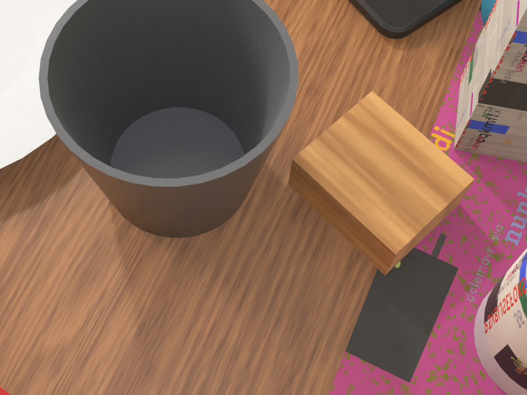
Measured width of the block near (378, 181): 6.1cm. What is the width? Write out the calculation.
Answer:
Physical span = 6.1 cm (given)
There's nothing to calculate: the width is 6.1 cm.
